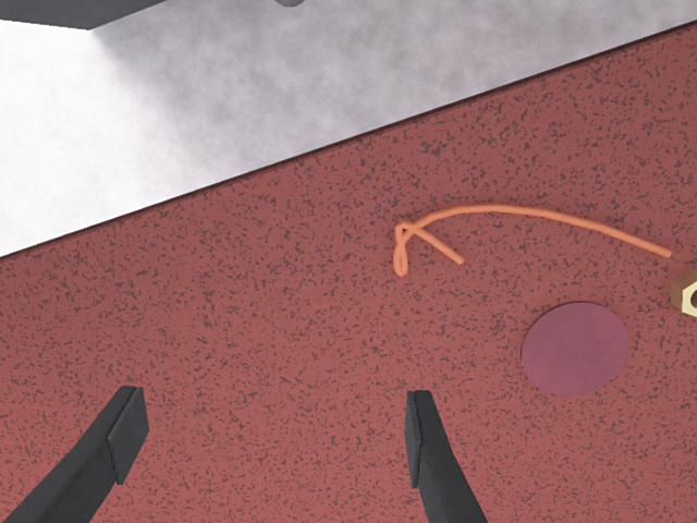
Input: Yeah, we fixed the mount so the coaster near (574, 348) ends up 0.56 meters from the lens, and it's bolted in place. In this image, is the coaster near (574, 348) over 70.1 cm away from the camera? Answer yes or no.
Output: No
